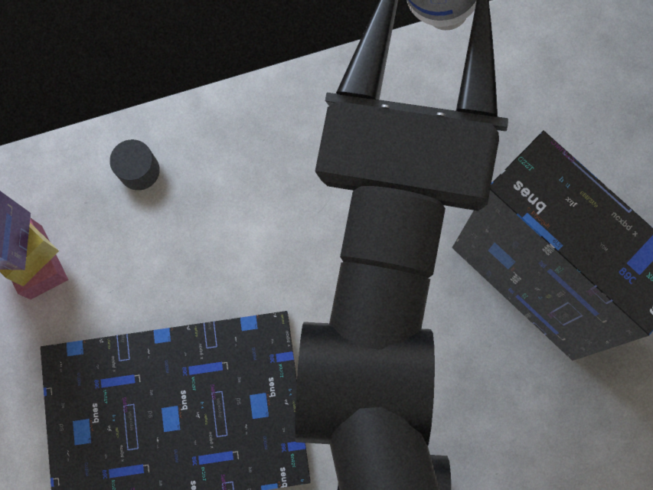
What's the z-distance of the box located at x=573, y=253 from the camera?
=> 62.8 centimetres
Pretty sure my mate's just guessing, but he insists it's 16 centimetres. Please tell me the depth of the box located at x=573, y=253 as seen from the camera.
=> 62.8 centimetres
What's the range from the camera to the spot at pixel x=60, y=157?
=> 87 centimetres
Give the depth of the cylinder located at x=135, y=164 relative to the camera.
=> 83.1 centimetres
